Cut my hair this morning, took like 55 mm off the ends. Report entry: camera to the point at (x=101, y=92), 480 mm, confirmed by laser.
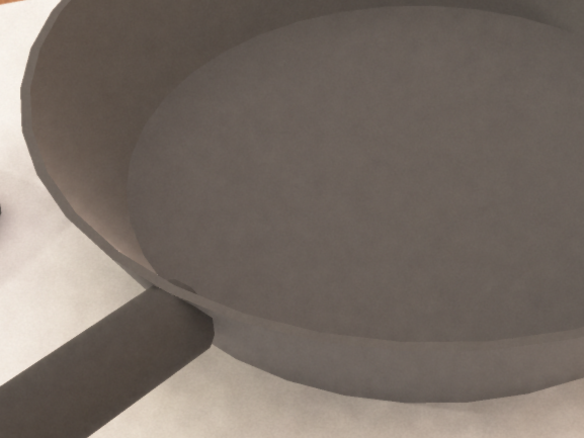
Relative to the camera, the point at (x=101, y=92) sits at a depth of 480 mm.
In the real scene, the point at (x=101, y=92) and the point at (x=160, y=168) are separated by 31 mm, point to point.
